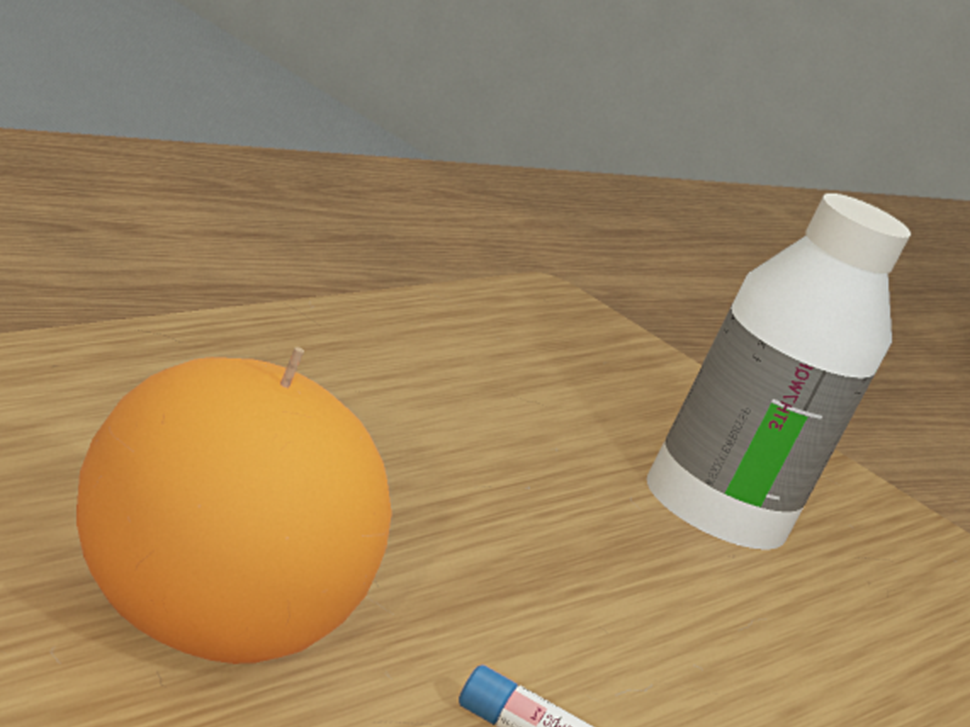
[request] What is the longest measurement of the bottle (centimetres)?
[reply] 11.8
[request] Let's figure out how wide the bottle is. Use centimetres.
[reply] 5.1
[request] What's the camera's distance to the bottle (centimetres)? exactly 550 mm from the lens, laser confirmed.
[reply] 55
